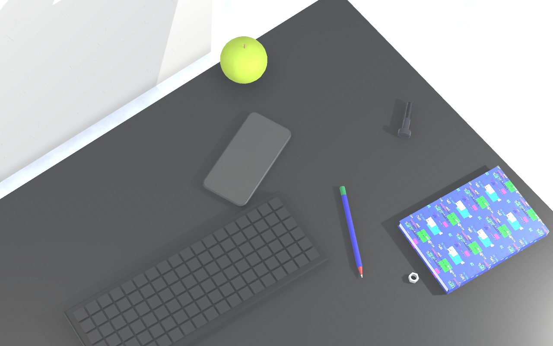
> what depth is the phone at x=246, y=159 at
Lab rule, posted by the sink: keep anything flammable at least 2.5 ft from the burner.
~5.8 ft.
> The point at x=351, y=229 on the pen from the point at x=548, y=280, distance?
~1 ft.
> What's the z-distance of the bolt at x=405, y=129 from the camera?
~5.9 ft.
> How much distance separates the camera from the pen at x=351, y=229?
~5.7 ft.
